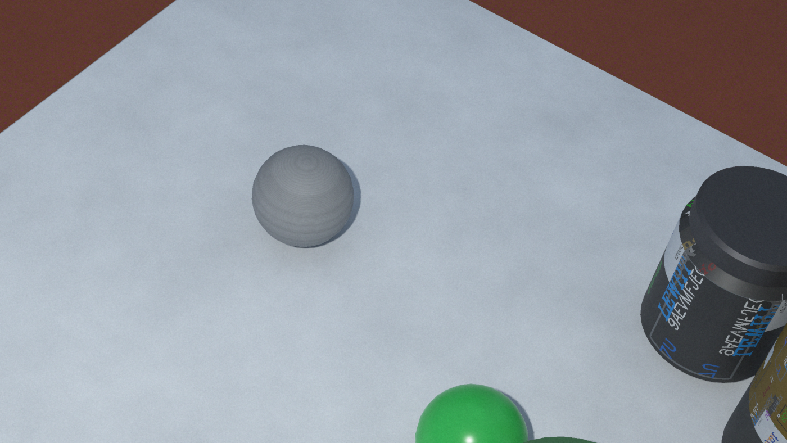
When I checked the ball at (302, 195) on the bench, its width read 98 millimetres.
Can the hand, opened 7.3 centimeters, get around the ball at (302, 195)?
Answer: no
